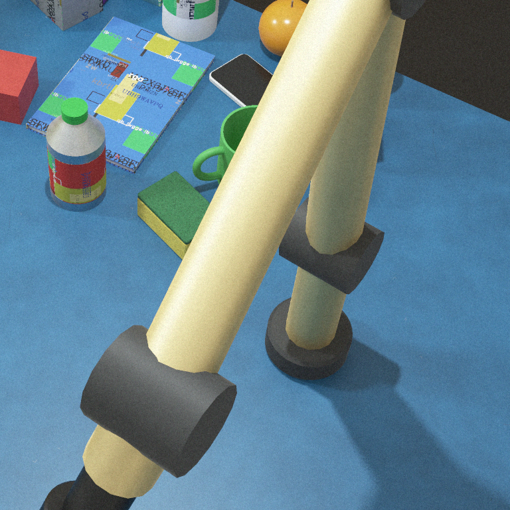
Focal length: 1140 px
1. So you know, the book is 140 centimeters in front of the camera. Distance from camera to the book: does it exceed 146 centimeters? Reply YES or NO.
NO.
